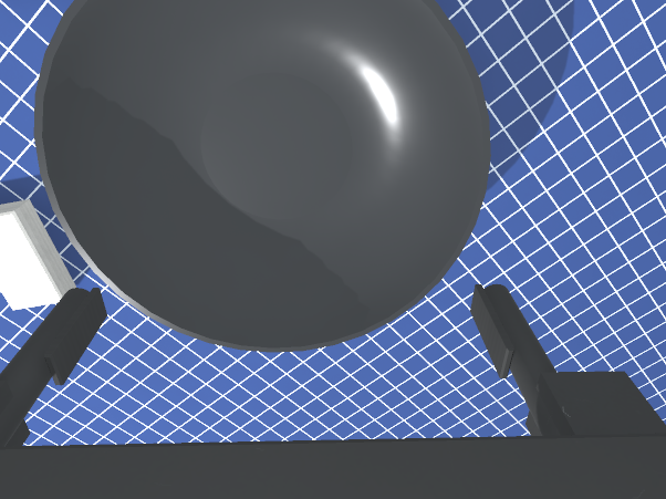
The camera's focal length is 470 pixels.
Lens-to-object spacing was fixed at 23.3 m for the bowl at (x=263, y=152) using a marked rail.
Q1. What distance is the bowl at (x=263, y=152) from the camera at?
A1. I think there's been a mix-up: it looks like 23.3cm, not 23.3 m.

